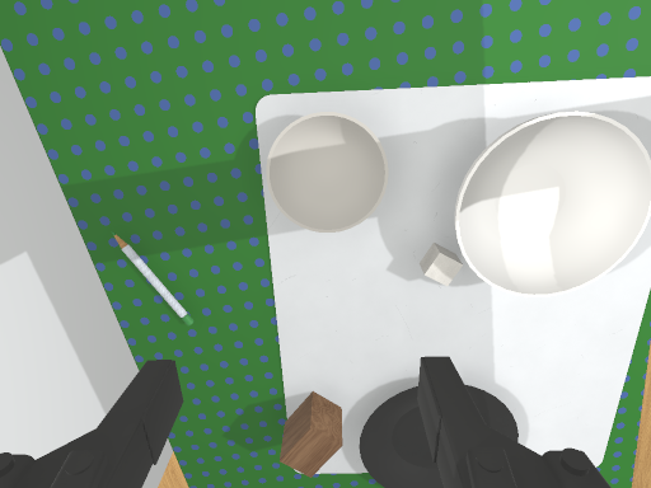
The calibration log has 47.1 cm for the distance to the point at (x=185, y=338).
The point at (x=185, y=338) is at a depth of 47.1 cm.
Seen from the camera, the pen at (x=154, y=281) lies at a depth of 43.5 cm.
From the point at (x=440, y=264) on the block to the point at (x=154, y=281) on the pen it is 29.2 cm.
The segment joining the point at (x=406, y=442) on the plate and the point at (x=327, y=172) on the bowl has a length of 35.2 cm.
